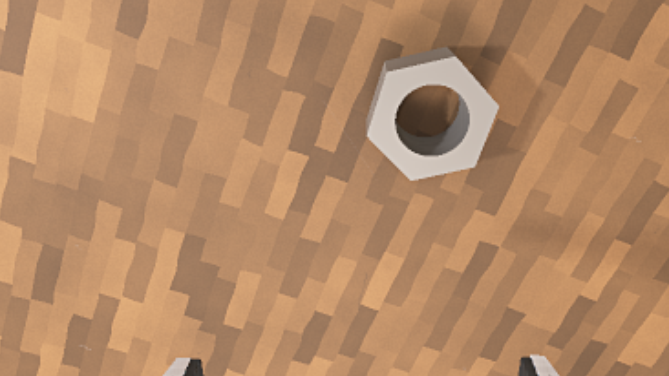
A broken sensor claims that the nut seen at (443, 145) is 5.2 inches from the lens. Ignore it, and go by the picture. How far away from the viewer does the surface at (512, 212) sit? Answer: 7.9 inches
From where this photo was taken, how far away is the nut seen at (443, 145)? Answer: 7 inches
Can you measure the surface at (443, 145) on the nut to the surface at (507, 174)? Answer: 1.3 inches
